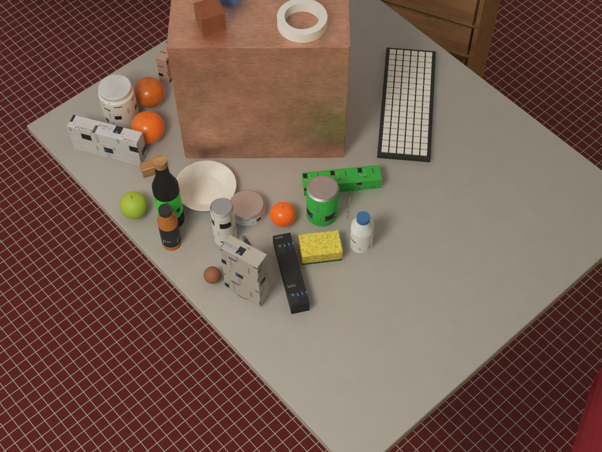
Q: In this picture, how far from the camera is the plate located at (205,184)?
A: Maybe 2.4 m.
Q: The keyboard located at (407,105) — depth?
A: Looks like 2.51 m.
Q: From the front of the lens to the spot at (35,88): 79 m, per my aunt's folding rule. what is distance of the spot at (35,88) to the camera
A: It looks closer to 3.73 m, so I'd double-check that 79 m.
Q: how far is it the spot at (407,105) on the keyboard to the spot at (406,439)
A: About 1.05 m apart.
